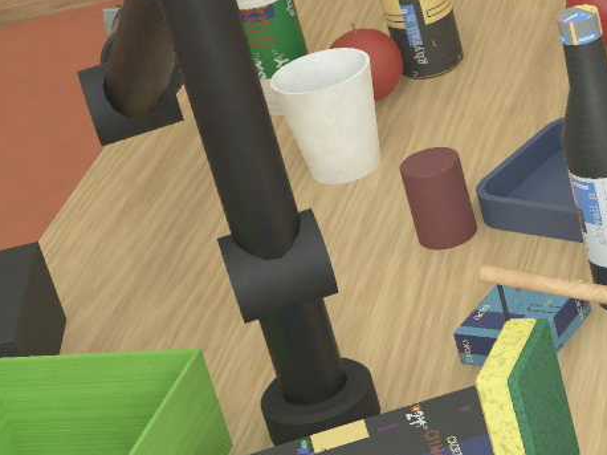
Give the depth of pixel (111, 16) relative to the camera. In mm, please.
1765 millimeters
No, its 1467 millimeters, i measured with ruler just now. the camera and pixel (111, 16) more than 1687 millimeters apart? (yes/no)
no
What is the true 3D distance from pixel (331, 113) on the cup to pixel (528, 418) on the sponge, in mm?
607 millimeters
